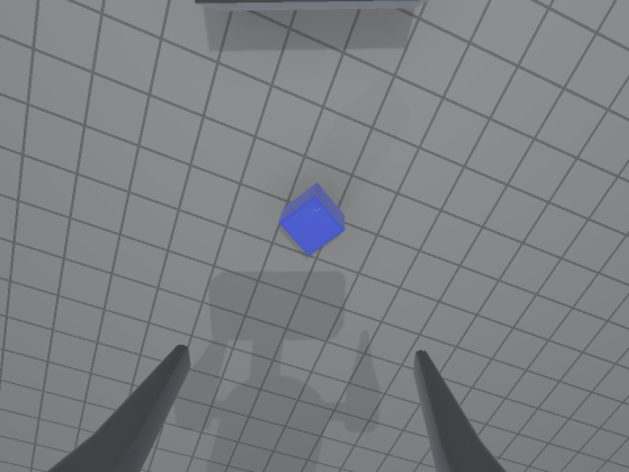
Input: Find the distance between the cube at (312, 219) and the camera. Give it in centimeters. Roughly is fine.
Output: Roughly 21 centimeters.
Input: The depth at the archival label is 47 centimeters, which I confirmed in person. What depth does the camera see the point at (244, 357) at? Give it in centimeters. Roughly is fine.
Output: Somewhere near 28 centimeters.
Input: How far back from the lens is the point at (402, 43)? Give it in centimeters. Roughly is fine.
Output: Depth: 20 centimeters.
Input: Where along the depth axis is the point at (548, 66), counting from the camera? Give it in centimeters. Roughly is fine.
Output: I'd say 20 centimeters.
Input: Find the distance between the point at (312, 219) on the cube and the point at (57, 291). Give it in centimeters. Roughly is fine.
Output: My estimate is 17 centimeters.
